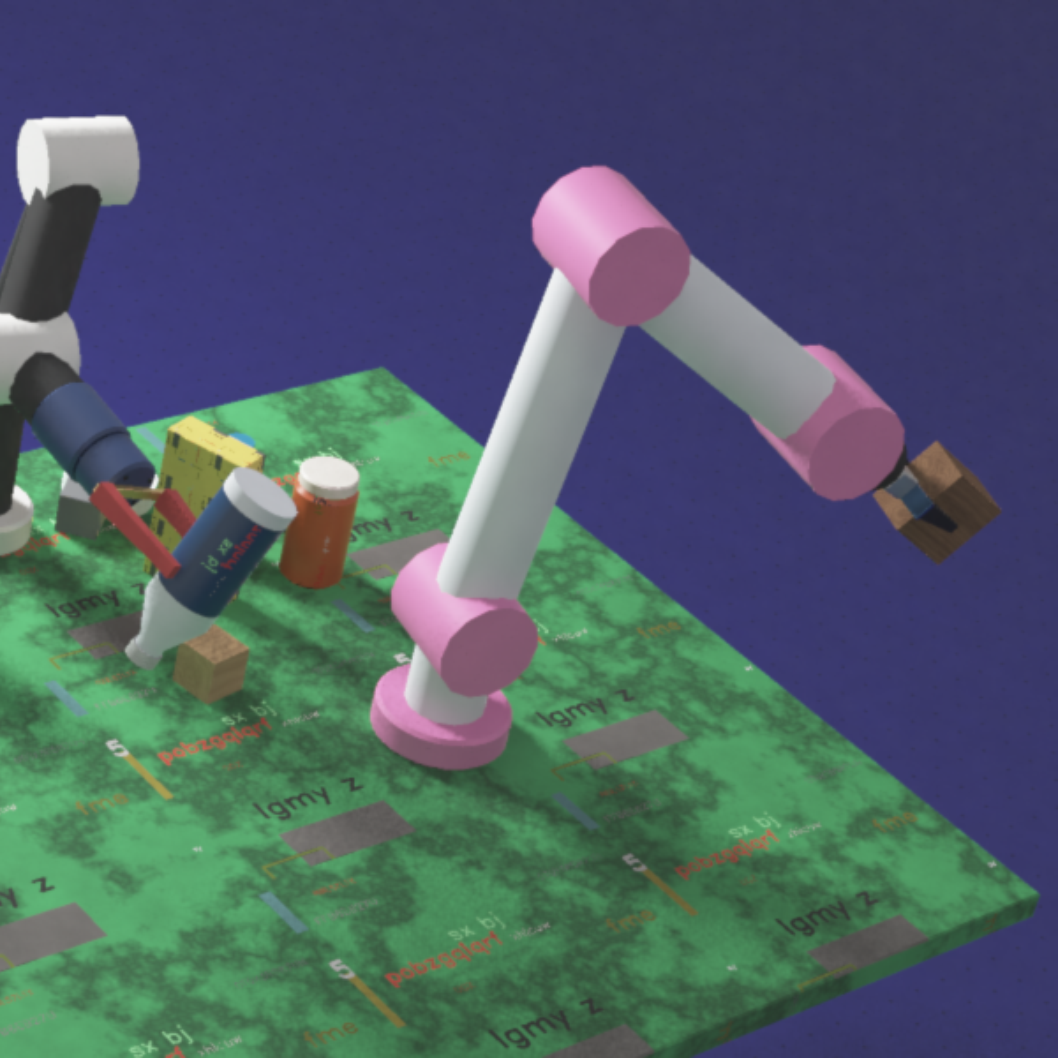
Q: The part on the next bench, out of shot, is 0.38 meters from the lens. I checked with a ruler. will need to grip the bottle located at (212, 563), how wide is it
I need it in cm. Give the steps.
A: Depth ≈ 304.4 cm
Edge pixels: (174, 550), (233, 594)
Apparent size = sqrt((233 - 174)^2 + (594 - 550)^2) = 74 px
Focal length ≈ 3560 px
Actual size = depth * apparent size / focal length = 304.4 * 74 / 3560 = 6.3 cm
